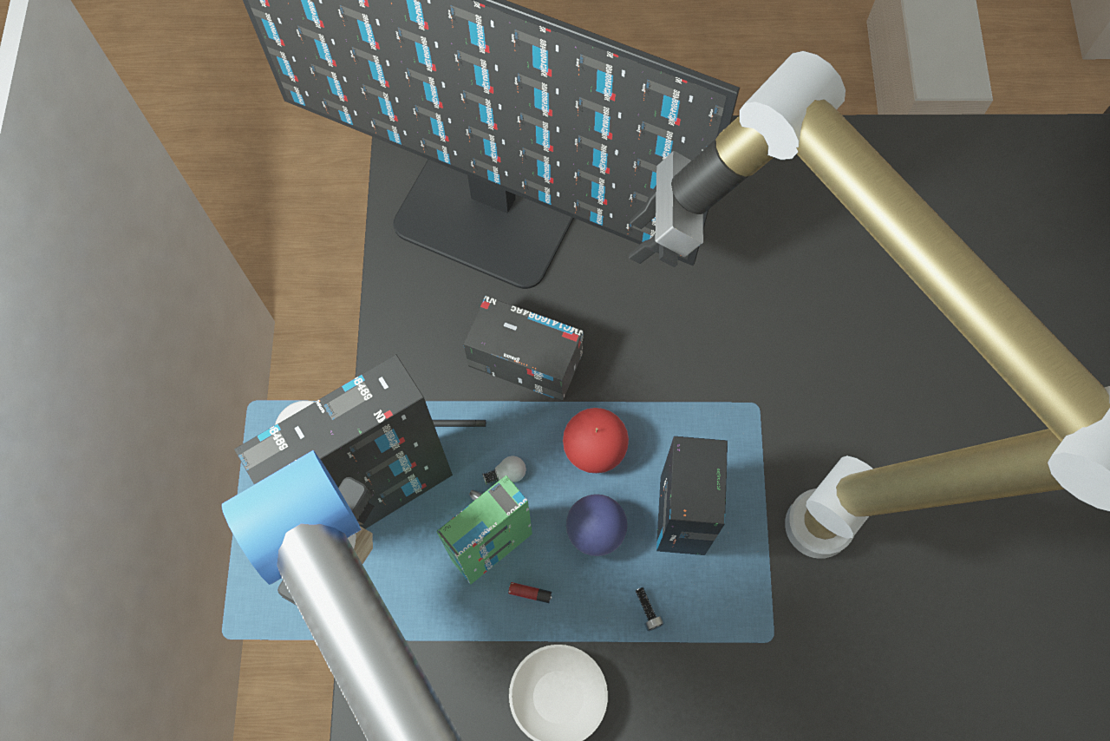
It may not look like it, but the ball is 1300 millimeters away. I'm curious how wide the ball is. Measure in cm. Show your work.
Depth = 130.0 cm (given)
Edges: (566, 524), (627, 524)
Apparent span = 627 - 566 = 61 px
Focal length ≈ 1070 px
Actual span = depth * apparent span / focal length = 130.0 * 61 / 1070 = 7.4 cm
